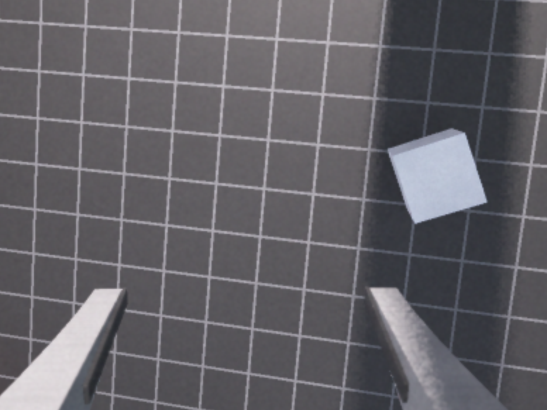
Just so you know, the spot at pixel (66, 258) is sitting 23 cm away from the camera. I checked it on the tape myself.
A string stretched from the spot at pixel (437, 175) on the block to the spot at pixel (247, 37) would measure 8.3 cm.
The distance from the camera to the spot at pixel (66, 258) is 23 cm.
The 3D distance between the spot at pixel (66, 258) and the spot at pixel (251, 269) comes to 7.5 cm.
